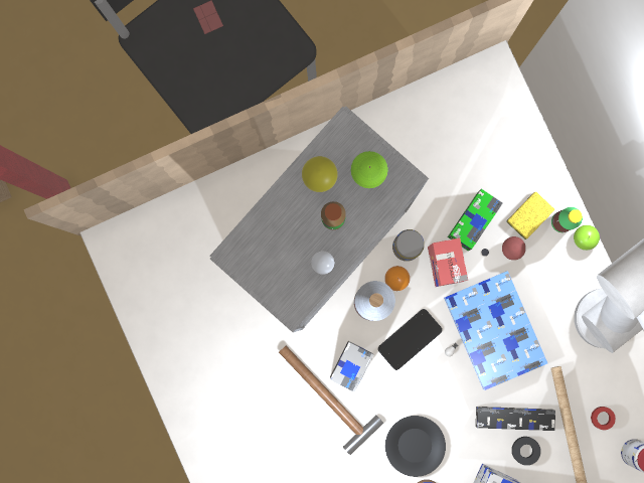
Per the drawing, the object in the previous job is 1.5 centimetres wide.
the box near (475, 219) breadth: 6 centimetres
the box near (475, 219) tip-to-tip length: 13 centimetres
